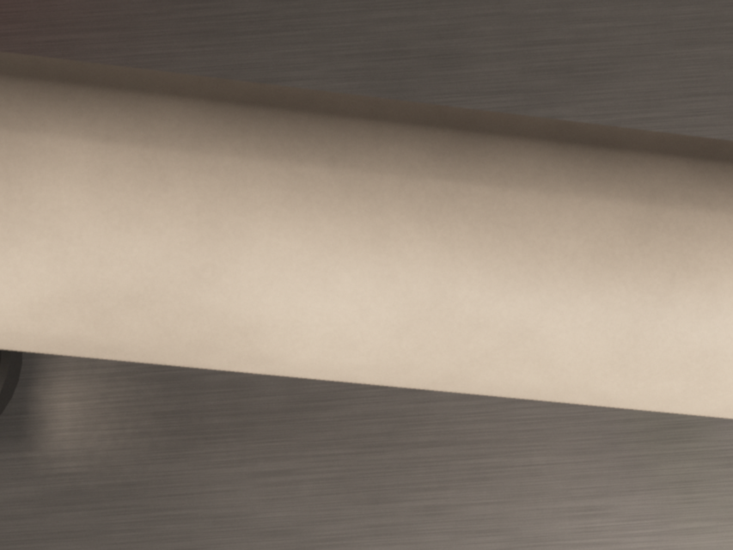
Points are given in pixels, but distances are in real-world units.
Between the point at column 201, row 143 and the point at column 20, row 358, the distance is 54.2 centimeters.
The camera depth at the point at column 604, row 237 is 29.5 centimeters.
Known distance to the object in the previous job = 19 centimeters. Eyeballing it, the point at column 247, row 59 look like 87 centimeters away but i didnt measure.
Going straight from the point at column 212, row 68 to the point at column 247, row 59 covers 2.2 centimeters.
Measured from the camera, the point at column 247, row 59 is 83.3 centimeters away.
